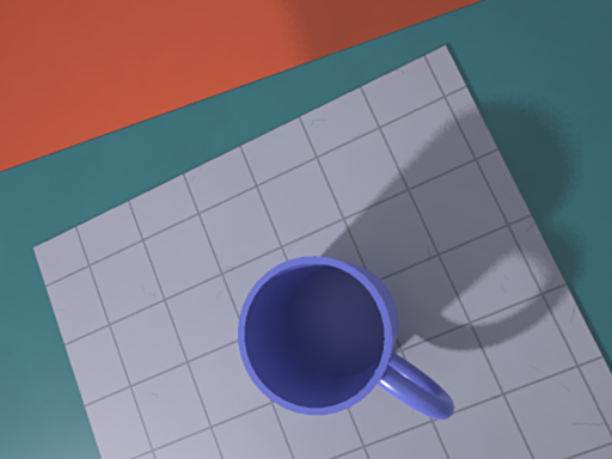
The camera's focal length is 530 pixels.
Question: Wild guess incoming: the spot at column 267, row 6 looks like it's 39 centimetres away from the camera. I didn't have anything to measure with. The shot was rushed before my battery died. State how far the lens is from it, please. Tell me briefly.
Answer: Somewhere near 121.9 centimetres.

